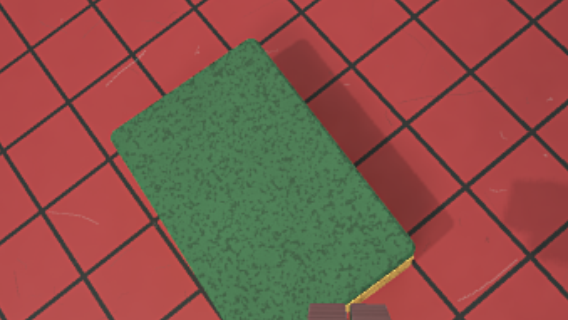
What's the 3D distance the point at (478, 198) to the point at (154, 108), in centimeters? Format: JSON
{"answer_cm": 11.9}

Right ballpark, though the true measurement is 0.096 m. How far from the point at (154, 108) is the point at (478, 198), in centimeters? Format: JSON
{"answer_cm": 9.6}

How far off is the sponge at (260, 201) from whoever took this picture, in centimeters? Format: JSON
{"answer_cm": 15.4}

